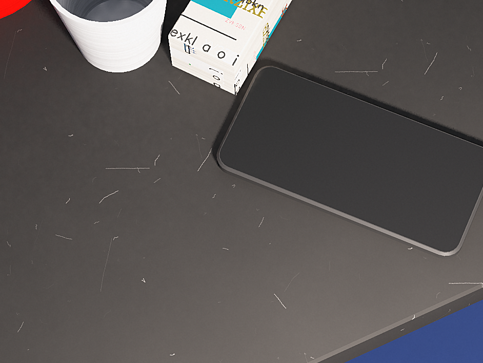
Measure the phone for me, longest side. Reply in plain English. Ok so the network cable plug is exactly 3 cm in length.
The true length of the phone, not its pixel size, is 16 cm.

